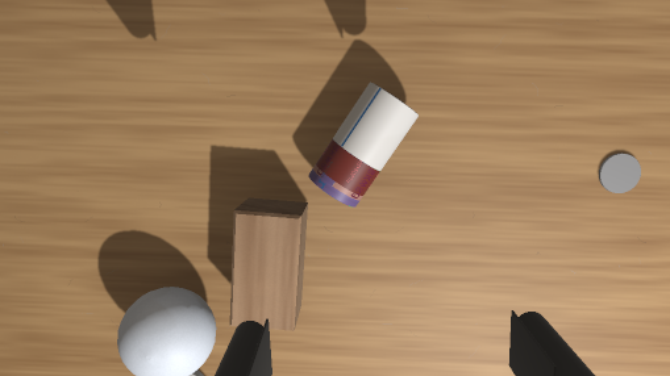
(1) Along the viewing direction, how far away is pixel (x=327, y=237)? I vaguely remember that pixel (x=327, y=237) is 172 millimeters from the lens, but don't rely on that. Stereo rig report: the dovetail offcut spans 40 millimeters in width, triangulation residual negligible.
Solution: Roughly 233 millimeters from the viewpoint.
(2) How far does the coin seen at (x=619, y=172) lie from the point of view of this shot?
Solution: It's roughly 220 millimeters from the lens.
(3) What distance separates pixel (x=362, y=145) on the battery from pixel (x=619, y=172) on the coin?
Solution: Looks like 125 millimeters.
